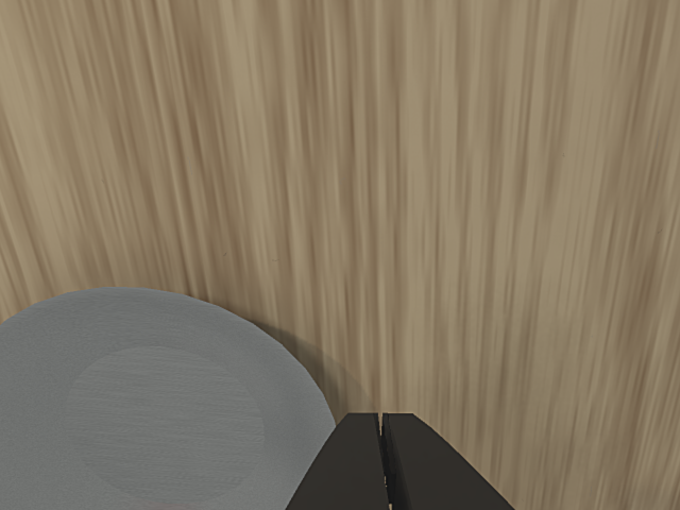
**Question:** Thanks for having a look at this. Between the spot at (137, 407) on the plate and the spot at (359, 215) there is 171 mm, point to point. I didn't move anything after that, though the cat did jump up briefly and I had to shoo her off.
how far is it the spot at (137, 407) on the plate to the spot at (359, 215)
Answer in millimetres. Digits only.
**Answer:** 171

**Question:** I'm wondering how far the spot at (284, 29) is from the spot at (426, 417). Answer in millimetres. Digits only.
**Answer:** 223

